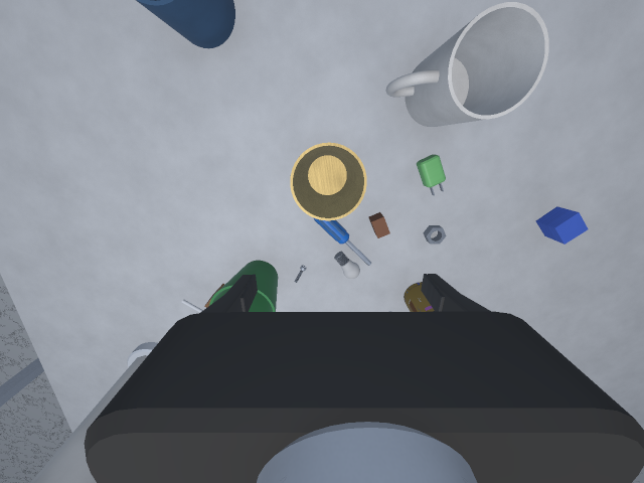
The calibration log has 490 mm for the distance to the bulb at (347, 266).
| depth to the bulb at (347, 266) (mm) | 490 |
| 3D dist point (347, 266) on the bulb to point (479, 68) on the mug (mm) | 378 |
